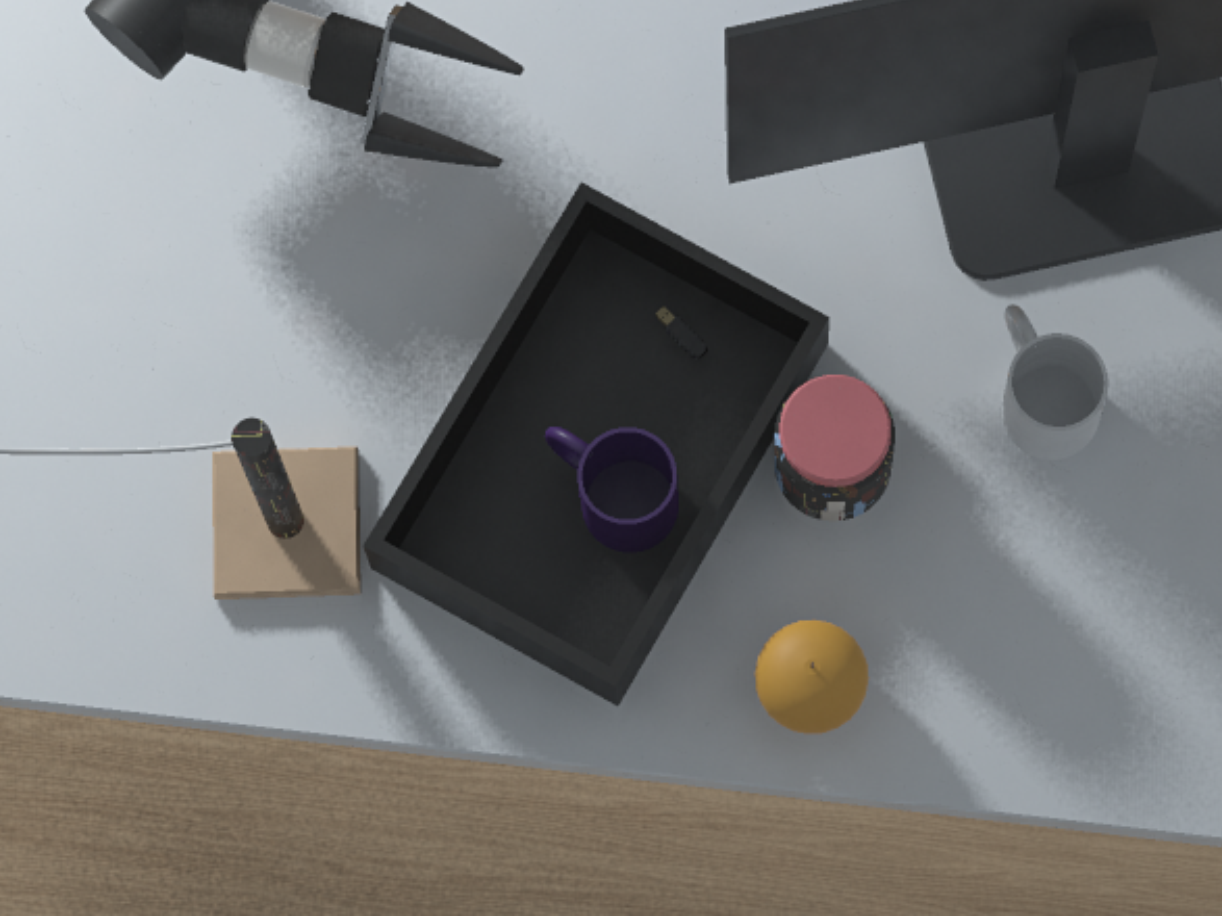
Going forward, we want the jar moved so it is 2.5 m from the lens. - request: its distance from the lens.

Around 3.4 m.

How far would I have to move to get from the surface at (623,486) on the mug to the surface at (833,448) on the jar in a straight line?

Around 0.2 m.

